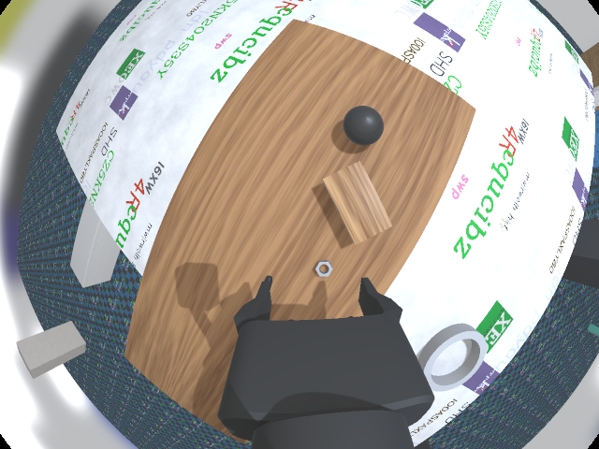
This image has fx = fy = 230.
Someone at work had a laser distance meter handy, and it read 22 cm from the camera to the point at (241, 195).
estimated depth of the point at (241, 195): 22 cm
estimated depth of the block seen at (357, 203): 18.3 cm
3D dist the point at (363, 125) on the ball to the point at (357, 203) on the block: 6.5 cm
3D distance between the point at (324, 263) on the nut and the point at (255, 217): 7.9 cm
